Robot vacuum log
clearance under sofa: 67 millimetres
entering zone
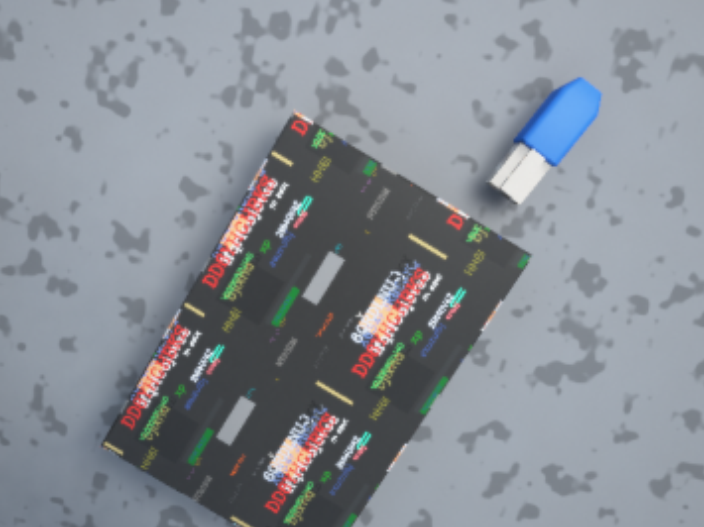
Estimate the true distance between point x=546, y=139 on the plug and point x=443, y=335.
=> Around 66 millimetres.
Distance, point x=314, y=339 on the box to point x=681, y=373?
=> It's about 123 millimetres.
